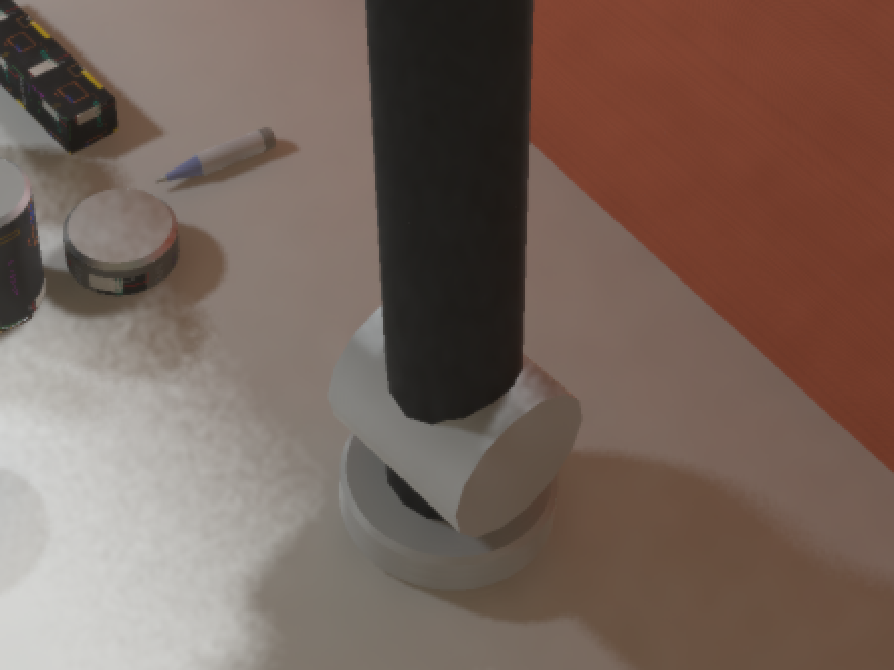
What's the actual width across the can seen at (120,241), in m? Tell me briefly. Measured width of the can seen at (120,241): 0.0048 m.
Roughly 0.08 m. The 0.0048 m figure must have the wrong number or unit.

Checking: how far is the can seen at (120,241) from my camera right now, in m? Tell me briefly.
Around 1.35 m.

